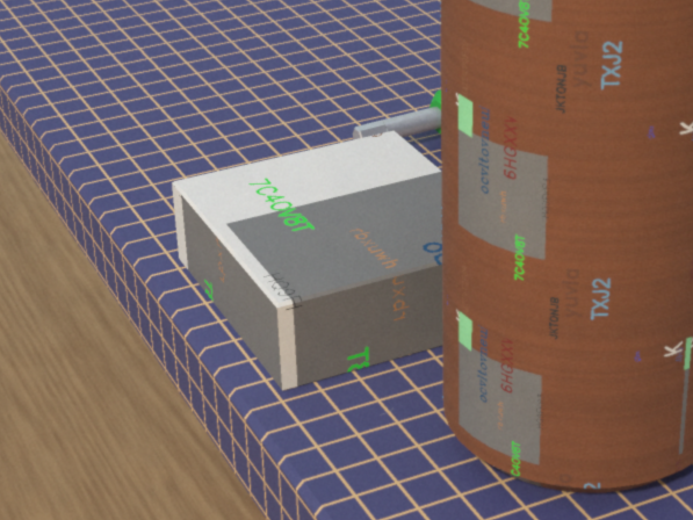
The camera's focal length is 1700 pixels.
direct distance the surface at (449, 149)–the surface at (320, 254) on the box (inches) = 3.4
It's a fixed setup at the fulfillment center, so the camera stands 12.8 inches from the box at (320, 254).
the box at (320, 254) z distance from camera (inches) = 12.8
